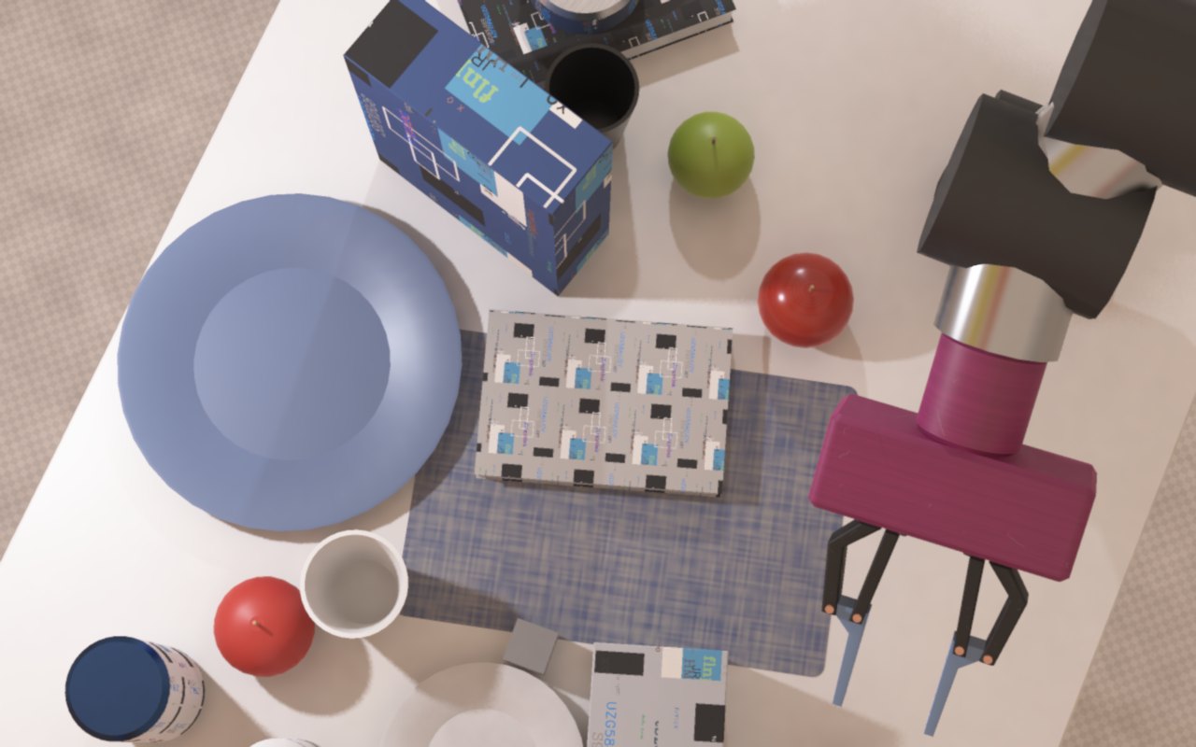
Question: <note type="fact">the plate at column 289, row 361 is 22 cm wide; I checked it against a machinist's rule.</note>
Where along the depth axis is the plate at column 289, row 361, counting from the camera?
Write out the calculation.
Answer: True span = 22.0 cm (from the question)
Edge pixels: (117, 362), (461, 362)
Span in pixels = 461 - 117 = 344 px
Focal length ≈ 1950 px
Depth = focal length * true span / span in pixels = 1950 * 22.0 / 344 = 124.7 cm
